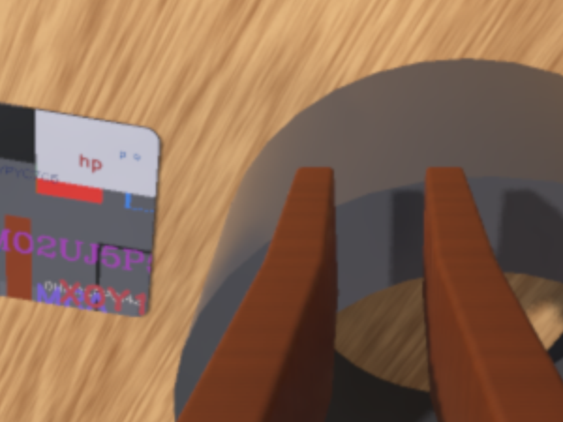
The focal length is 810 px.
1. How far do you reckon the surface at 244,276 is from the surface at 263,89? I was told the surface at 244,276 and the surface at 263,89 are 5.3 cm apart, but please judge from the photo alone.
Approximately 5 cm.
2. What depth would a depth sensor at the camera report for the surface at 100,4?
Approximately 16.8 cm.
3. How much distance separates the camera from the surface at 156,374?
Approximately 22.3 cm.
